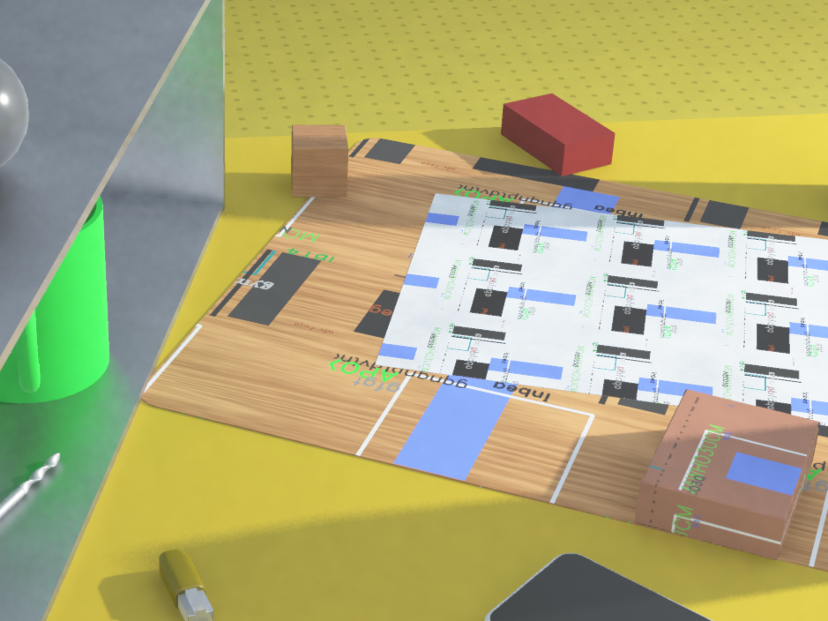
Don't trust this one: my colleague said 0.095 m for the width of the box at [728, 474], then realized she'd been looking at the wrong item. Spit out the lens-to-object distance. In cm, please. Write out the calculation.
True size ≈ 7.0 cm
Endpoints: (655, 452), (801, 492)
Apparent size = sqrt((801 - 655)^2 + (492 - 452)^2) = 151 px
Focal length ≈ 1790 px
Depth = focal length * true size / apparent size = 1790 * 7.0 / 151 = 83.0 cm
